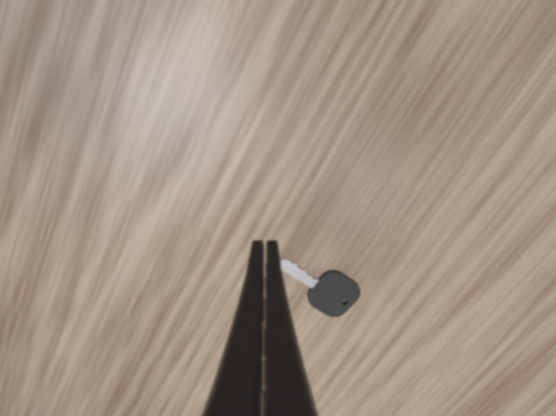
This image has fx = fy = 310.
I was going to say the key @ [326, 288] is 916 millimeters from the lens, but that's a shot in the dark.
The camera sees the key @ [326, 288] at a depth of 184 millimeters.
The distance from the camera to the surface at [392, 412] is 225 millimeters.
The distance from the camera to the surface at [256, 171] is 162 millimeters.
